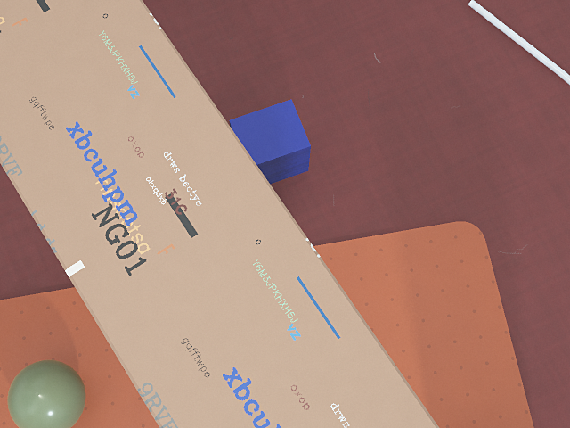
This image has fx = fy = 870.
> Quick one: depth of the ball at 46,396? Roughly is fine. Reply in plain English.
That's 44 cm.
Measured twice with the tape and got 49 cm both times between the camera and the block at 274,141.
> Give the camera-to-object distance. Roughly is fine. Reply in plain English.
The camera is 49 cm from the block at 274,141.
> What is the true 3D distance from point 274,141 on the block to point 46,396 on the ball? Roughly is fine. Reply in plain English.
18 cm
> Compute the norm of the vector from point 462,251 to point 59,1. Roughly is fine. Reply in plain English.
I get 32 cm.
